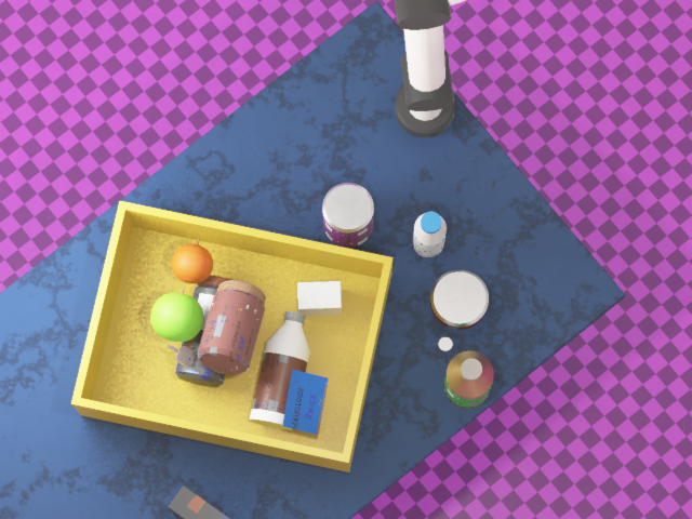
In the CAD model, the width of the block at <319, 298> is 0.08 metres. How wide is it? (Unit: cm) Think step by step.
Real span = 8.0 cm, as given
There's nothing to calculate: the width is 8.0 cm.
